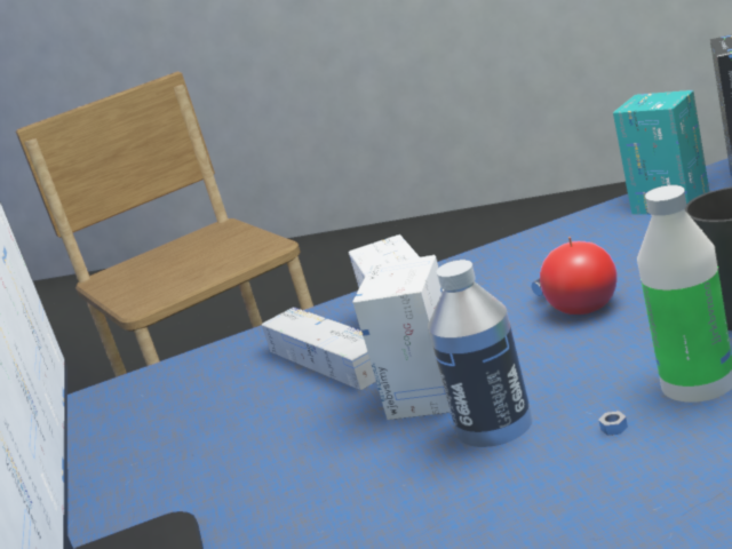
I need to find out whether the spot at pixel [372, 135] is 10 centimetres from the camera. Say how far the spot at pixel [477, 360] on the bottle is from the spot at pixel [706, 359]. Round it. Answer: Approx. 19 centimetres
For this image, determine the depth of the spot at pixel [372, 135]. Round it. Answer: Approx. 382 centimetres
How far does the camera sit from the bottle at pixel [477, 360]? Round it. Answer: Approx. 91 centimetres
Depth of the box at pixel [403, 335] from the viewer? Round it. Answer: Approx. 99 centimetres
